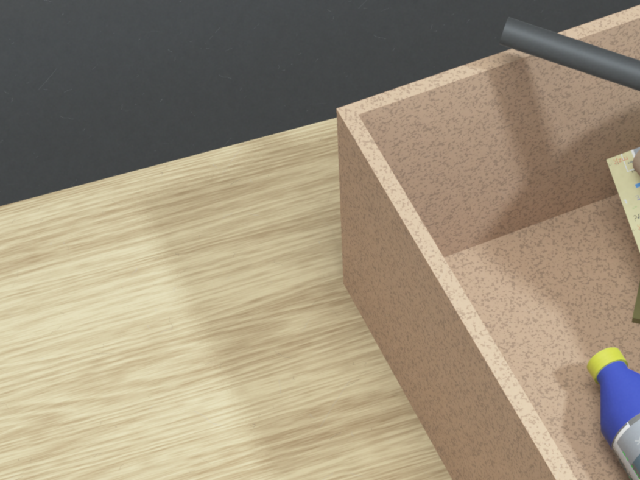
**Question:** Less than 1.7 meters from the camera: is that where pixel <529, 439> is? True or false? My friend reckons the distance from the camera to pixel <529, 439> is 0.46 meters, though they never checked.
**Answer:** True

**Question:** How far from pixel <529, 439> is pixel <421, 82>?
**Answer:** Between pixel <421, 82> and pixel <529, 439>, the distance is 0.33 meters.

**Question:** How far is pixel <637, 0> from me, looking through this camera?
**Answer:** In camera coordinates, pixel <637, 0> has a depth of 2.19 meters.

